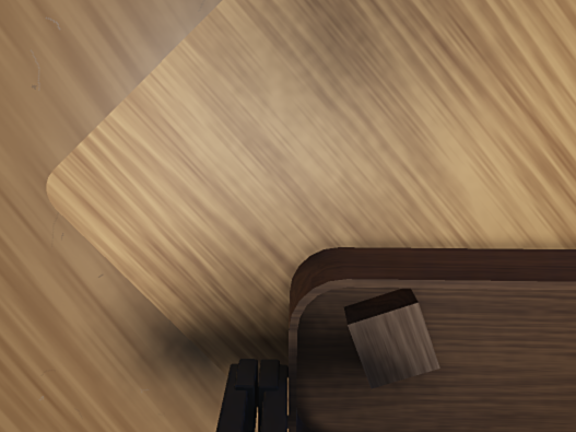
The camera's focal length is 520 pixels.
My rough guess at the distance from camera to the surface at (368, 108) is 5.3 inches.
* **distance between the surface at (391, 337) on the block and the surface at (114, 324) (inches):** 4
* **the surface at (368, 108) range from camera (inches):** 6.6
